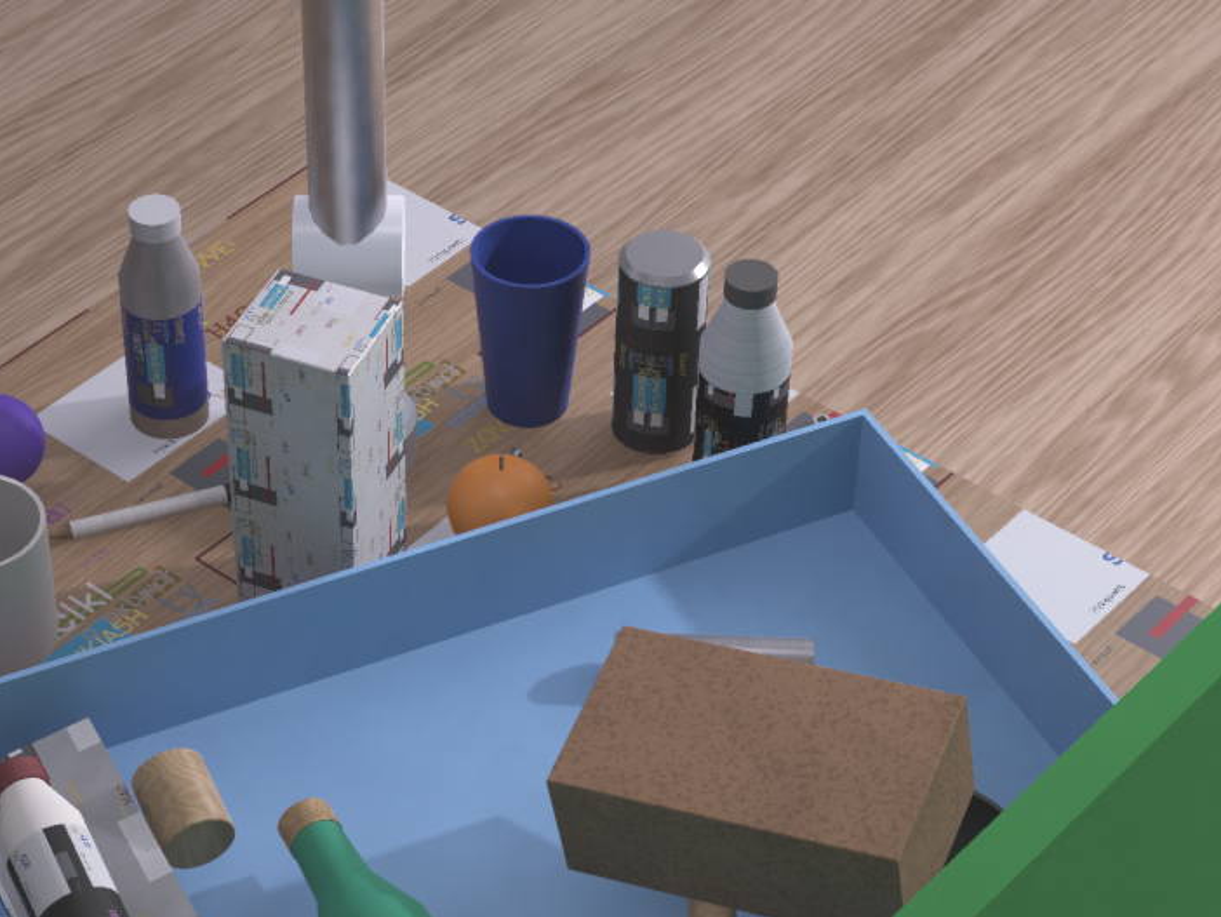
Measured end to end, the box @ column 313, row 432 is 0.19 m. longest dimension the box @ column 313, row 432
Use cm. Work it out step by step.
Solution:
Physical size ~ 19.0 cm (given)
So the length is 19.0 cm.
